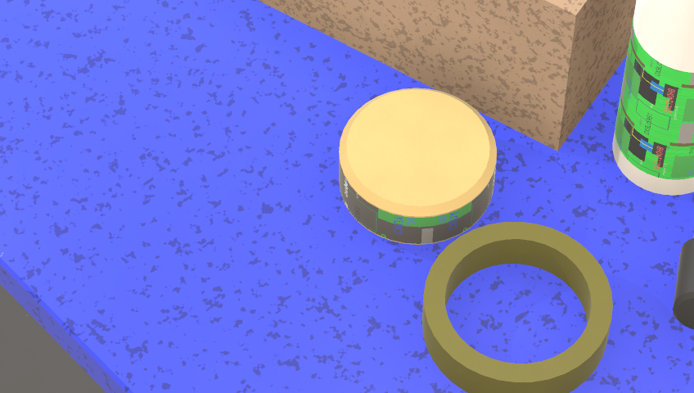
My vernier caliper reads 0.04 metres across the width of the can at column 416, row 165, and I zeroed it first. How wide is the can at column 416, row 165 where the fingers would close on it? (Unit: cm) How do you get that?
Real size = 4.0 cm (given)
No estimate is needed, so the answer is 4.0 cm.
